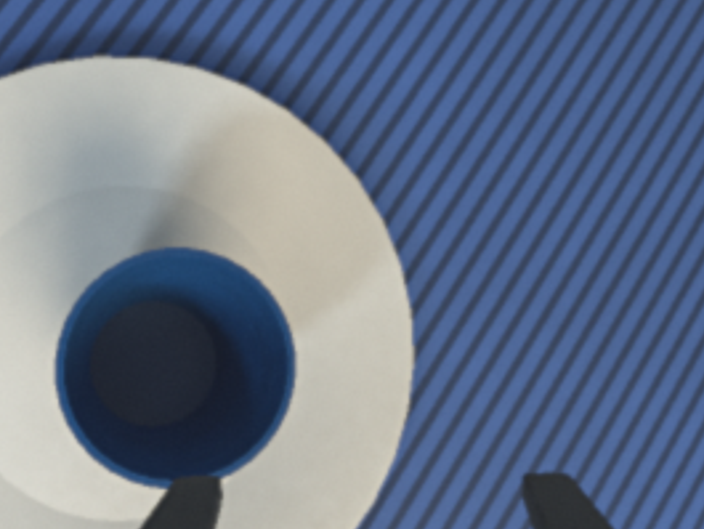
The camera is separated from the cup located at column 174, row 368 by 45.5 centimeters.
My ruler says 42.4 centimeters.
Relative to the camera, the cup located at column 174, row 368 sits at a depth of 42.4 centimeters.
